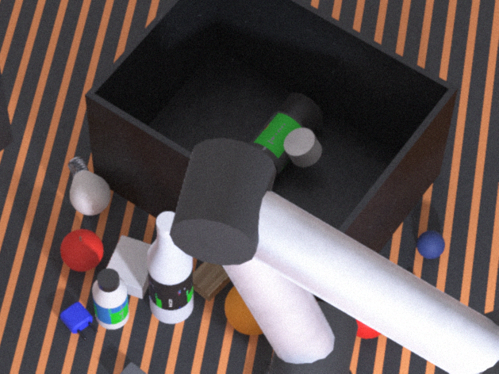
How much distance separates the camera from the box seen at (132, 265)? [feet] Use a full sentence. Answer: Relative to the camera, the box seen at (132, 265) sits at a depth of 8 ft.
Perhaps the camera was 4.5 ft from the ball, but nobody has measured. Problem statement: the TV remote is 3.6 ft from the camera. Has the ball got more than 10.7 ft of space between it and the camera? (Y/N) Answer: N
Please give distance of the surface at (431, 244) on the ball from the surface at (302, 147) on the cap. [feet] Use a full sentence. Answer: The segment joining the surface at (431, 244) on the ball and the surface at (302, 147) on the cap has a length of 0.7 ft.
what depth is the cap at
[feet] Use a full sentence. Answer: The distance from the camera to the cap is 8.1 ft.
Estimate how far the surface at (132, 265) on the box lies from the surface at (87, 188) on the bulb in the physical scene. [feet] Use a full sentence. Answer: A straight line from the surface at (87, 188) on the bulb to the surface at (132, 265) on the box would be 0.4 ft long.
